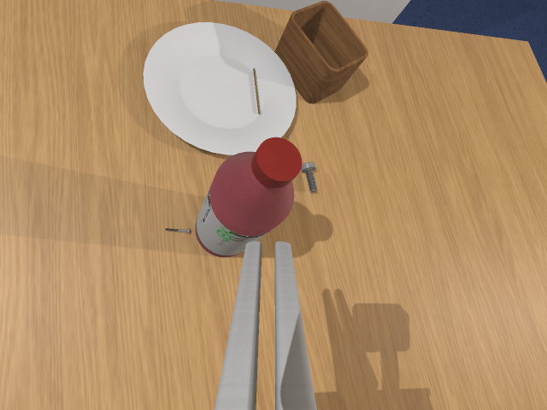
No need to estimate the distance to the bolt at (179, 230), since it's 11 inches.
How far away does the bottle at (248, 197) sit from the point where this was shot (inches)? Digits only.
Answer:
7
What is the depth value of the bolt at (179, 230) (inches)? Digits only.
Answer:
11
